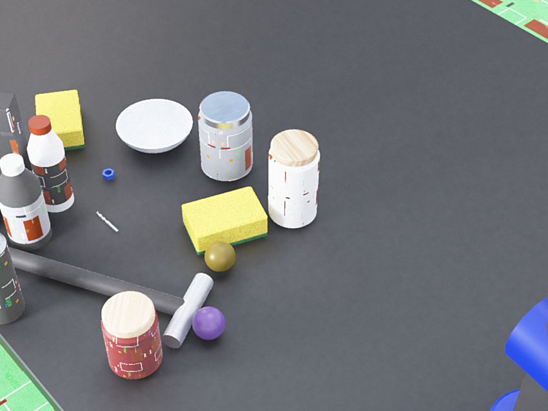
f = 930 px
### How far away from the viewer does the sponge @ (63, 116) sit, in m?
about 1.477 meters

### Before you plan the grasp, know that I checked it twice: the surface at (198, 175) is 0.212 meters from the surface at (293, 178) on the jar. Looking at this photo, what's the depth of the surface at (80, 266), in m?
about 1.314 meters

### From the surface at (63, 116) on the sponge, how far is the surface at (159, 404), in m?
about 0.536 meters

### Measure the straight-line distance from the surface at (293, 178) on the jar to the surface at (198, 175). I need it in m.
0.212 meters

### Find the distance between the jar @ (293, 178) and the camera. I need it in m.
about 1.288 meters

